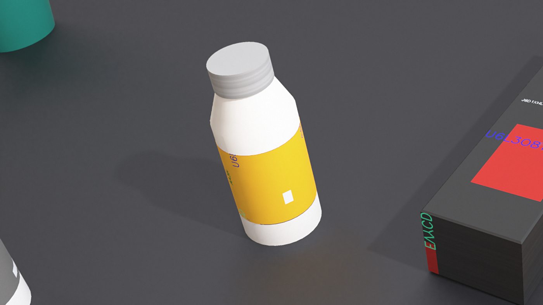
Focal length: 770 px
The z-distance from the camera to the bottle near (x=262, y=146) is 36.3 centimetres.
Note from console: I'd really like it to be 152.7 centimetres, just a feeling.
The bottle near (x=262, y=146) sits 36.3 centimetres from the camera.
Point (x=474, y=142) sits 43.3 centimetres from the camera.
